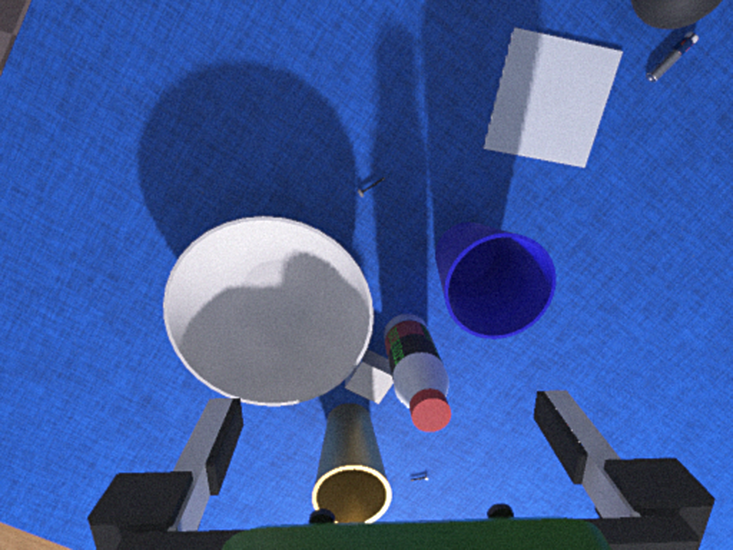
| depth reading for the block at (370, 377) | 0.43 meters |
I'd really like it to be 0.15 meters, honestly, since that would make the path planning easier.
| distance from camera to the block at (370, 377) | 0.43 meters |
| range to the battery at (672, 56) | 0.37 meters |
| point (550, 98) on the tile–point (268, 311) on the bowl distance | 0.32 meters |
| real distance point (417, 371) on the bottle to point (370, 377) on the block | 0.09 meters |
